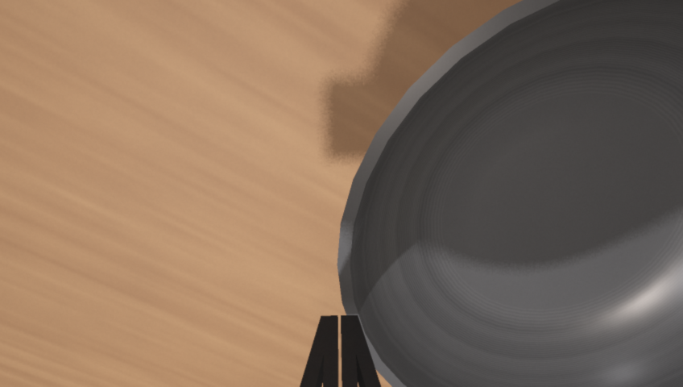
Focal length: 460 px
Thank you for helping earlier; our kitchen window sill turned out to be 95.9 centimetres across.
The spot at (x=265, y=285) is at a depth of 14.4 centimetres.
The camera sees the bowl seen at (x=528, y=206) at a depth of 12.9 centimetres.
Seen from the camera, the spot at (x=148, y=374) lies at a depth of 15.9 centimetres.
